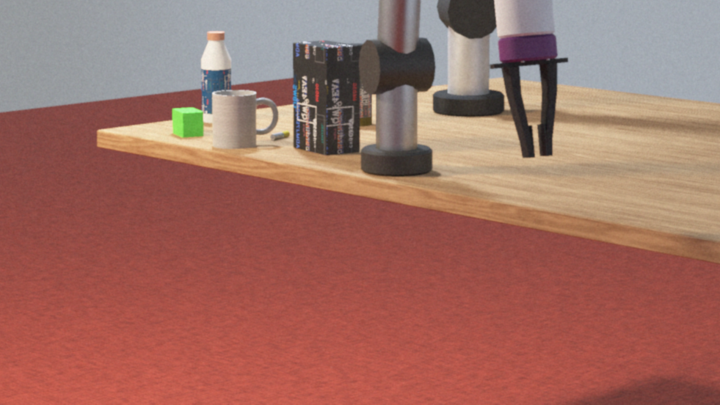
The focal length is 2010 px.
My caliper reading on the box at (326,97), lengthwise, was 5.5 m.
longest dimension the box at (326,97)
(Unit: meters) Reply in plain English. I think there's been a mix-up: it looks like 0.2 m, not 5.5 m.
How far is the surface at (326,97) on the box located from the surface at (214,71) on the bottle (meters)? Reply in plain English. ~0.4 m
